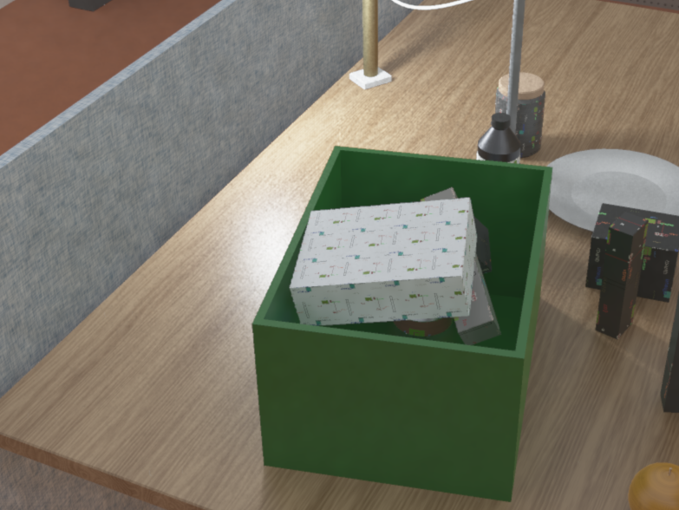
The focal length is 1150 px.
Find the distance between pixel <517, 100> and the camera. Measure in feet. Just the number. 6
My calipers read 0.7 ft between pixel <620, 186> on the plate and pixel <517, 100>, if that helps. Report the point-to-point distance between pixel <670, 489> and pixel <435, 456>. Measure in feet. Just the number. 0.8
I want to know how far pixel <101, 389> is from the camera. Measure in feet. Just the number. 4.6
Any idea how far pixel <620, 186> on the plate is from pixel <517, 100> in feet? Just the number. 0.7
